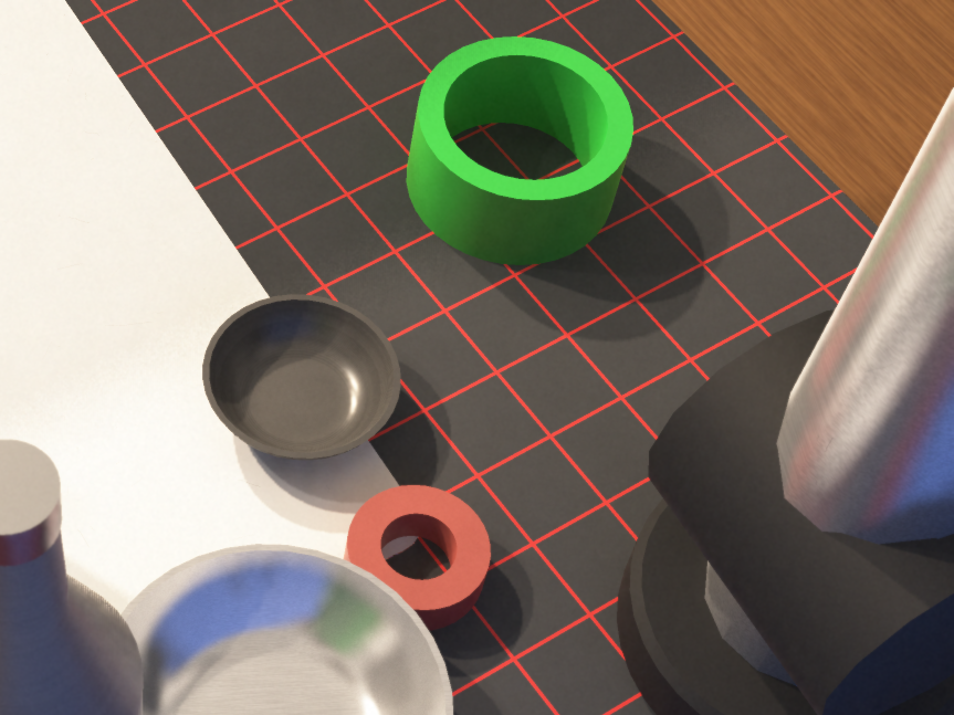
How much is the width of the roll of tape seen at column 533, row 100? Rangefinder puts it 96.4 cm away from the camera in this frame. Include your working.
Distance ≈ 96.4 cm (given)
Endpoints: (413, 130), (622, 171)
Apparent size = sqrt((622 - 413)^2 + (171 - 130)^2) = 213 px
Focal length ≈ 2110 px
Physical size = distance * apparent size / focal length = 96.4 * 213 / 2110 = 9.7 cm
